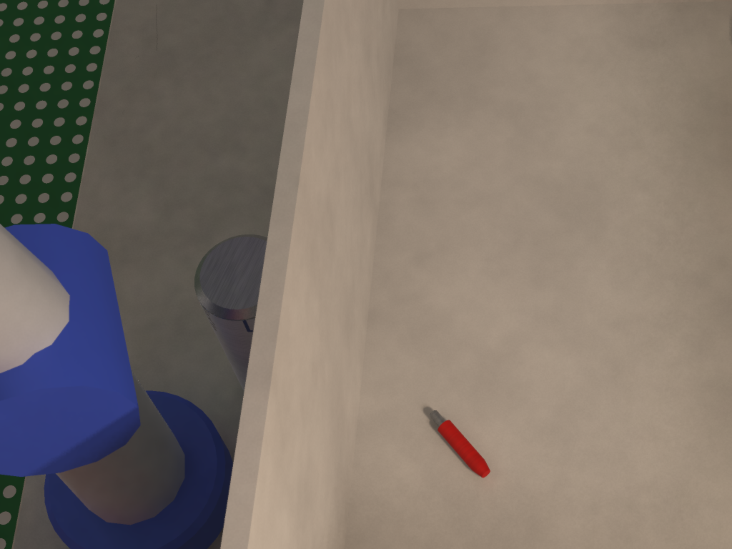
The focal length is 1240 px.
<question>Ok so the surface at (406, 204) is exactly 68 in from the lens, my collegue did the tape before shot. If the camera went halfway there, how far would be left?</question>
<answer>Going by the figure you gave, it's 34 in.</answer>
